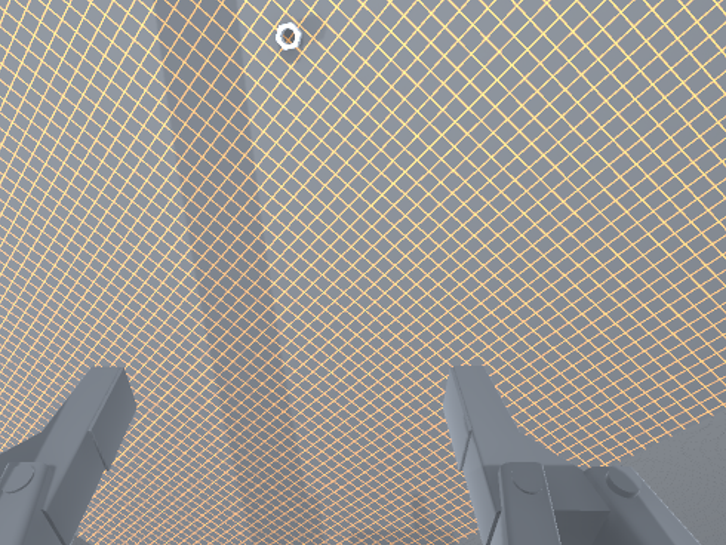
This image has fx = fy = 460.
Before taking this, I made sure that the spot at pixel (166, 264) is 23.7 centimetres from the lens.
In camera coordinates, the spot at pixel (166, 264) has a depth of 23.7 centimetres.
